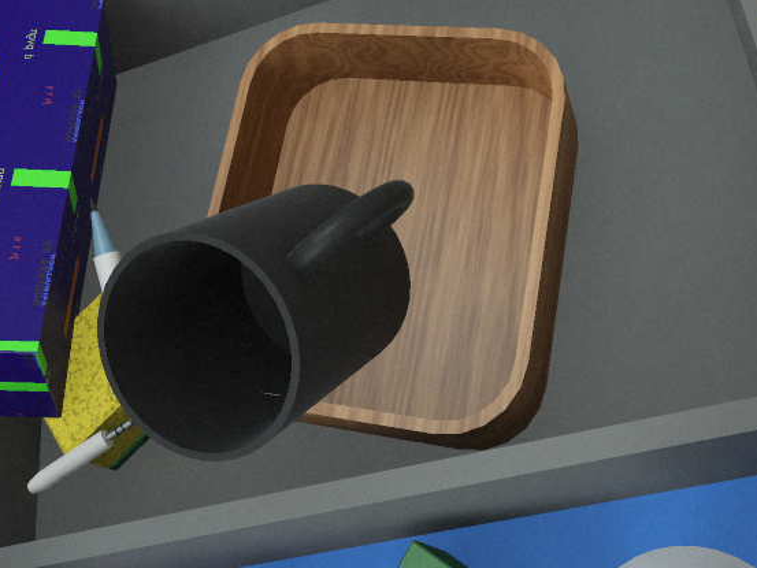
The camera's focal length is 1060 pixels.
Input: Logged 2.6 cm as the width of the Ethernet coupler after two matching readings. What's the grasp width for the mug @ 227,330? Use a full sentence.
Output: The width across the mug @ 227,330 works out to 7.6 cm.
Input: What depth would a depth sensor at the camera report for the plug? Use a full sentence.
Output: Along the camera's viewing axis, the plug is 47.4 cm out.
